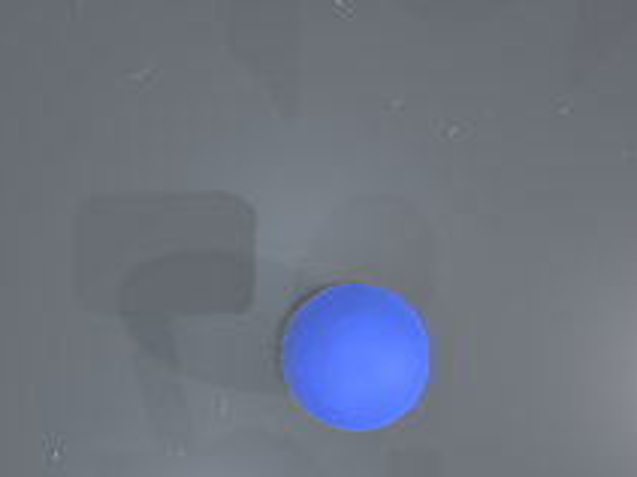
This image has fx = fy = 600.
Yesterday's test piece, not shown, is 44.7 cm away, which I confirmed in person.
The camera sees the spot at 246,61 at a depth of 29.8 cm.
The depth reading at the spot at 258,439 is 29.3 cm.
